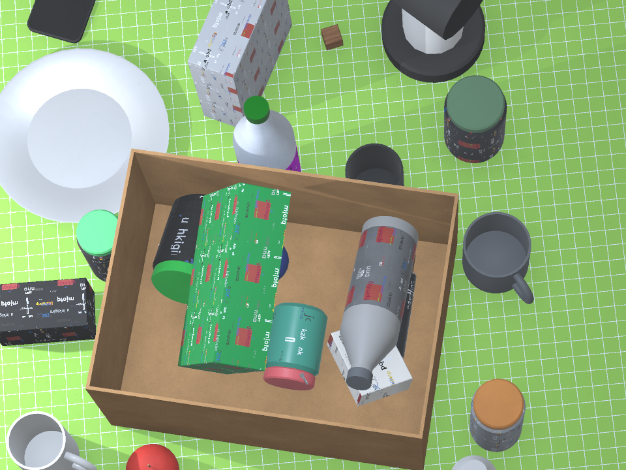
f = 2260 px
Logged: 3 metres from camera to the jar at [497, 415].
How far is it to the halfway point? That comes to 1.5 metres.
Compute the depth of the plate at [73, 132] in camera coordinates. It's 3.31 metres away.
